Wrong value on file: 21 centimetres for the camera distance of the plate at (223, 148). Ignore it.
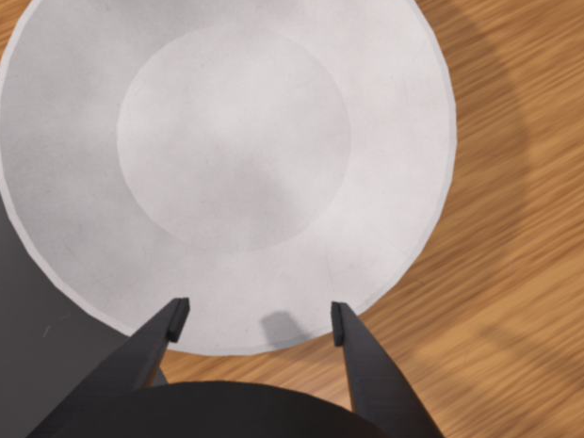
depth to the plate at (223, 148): 18 centimetres
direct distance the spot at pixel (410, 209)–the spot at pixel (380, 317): 5 centimetres
